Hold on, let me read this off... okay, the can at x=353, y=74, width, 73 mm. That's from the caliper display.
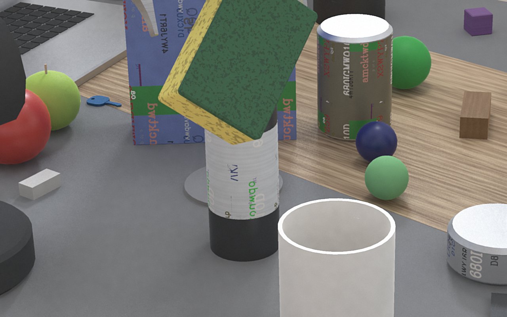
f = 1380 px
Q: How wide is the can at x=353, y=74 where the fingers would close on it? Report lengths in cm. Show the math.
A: Real size ≈ 7.3 cm (from the question)
So the width is 7.3 cm.
